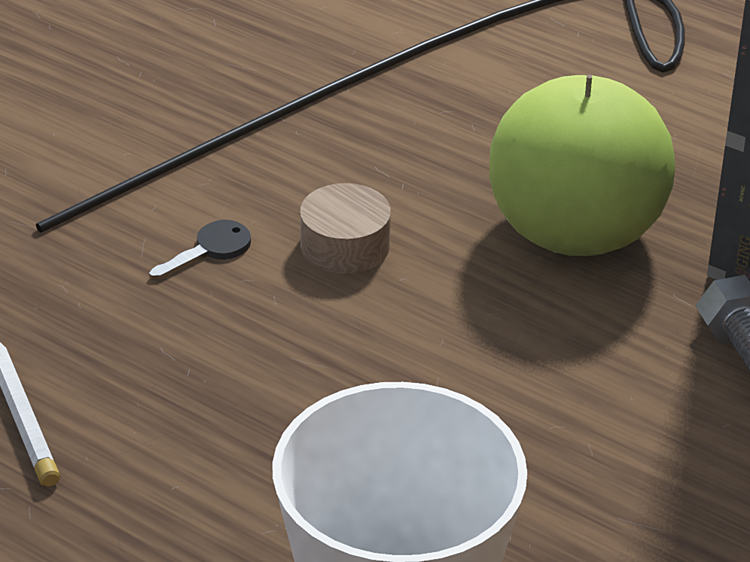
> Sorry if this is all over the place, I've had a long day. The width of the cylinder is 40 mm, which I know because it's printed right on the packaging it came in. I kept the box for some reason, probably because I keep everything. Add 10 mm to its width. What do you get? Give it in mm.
That comes to 50 mm.
